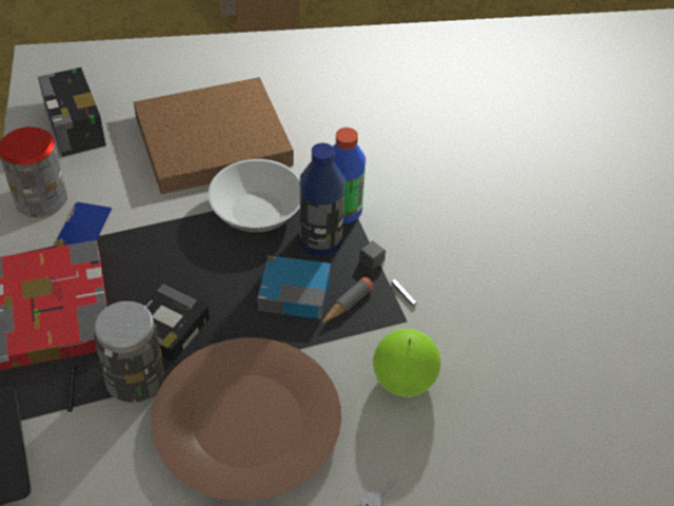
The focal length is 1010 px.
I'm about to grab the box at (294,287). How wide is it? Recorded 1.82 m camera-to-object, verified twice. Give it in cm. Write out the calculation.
Depth: about 182.0 cm (given)
Edge pixels: (261, 282), (327, 291)
Size in the image = sqrt((327 - 261)^2 + (291 - 282)^2) = 67 px
Physical size = depth * size in the image / focal length = 182.0 * 67 / 1010 = 12.1 cm
